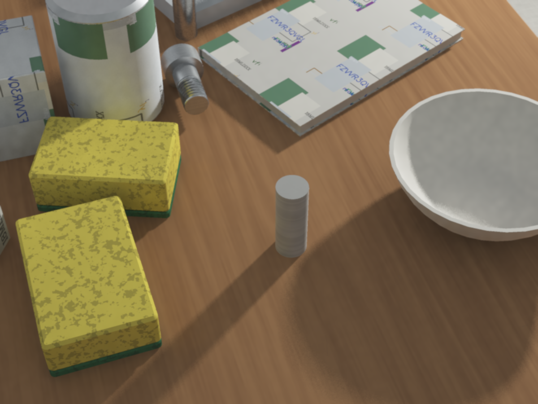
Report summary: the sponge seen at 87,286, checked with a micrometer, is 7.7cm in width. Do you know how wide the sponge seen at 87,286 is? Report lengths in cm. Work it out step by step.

Physical span ~ 7.7 cm (your figure)
No estimate is needed, so the answer is 7.7 cm.
